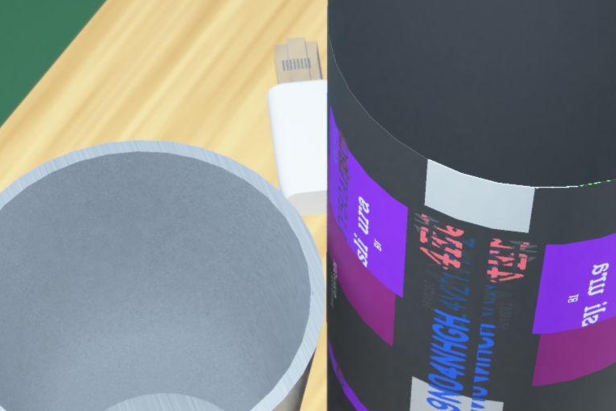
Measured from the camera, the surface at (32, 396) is 18.5 inches away.
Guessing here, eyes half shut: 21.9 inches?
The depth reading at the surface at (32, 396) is 18.5 inches.
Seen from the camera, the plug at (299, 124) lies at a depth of 21.2 inches.
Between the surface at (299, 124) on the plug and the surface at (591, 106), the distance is 8 inches.
